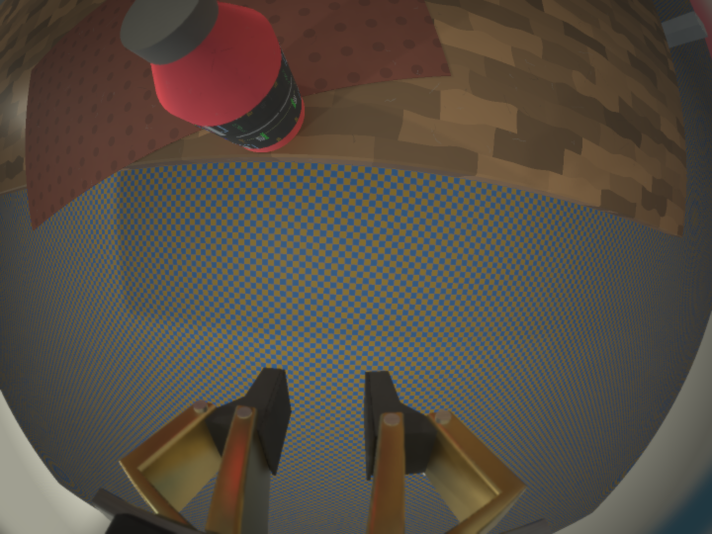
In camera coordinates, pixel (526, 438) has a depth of 1377 millimeters.
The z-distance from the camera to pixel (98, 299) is 1047 millimeters.
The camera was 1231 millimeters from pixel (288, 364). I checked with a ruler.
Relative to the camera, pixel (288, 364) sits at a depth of 1231 millimeters.
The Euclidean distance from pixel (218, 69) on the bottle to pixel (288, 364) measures 1294 millimeters.
